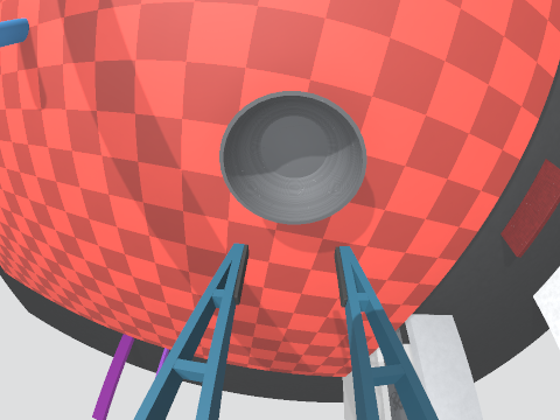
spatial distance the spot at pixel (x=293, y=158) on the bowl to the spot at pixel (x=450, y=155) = 140 millimetres
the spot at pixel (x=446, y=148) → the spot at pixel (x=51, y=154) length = 417 millimetres
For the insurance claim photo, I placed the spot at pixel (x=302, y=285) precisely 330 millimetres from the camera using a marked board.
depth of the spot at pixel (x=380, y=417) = 1635 millimetres
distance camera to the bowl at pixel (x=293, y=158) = 224 millimetres
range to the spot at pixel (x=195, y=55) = 181 millimetres
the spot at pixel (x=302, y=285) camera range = 330 millimetres
